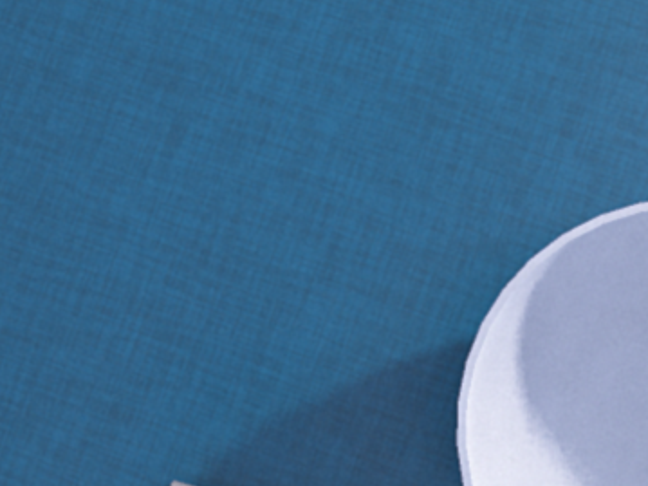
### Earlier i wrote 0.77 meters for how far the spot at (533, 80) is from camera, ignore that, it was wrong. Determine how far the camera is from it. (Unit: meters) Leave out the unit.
0.418

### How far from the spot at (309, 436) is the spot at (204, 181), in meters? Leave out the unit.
0.119

